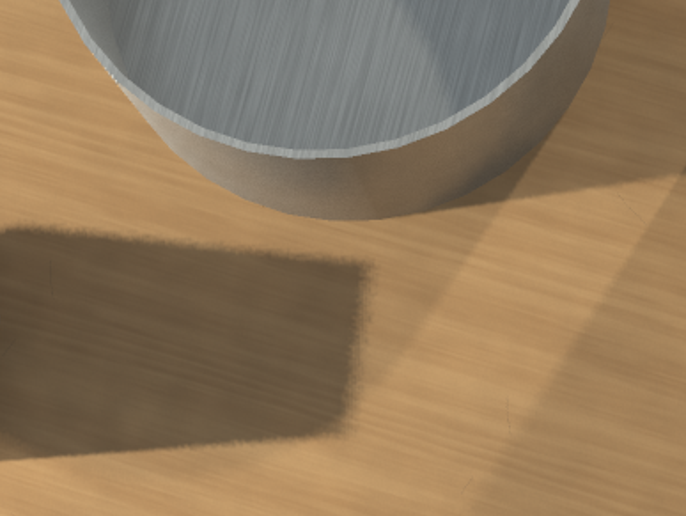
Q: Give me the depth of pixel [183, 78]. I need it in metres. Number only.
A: 1.34
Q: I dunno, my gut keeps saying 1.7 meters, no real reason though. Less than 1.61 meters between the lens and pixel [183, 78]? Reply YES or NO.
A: YES
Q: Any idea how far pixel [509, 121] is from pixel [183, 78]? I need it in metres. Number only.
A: 0.15
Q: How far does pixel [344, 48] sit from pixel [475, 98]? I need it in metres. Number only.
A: 0.05
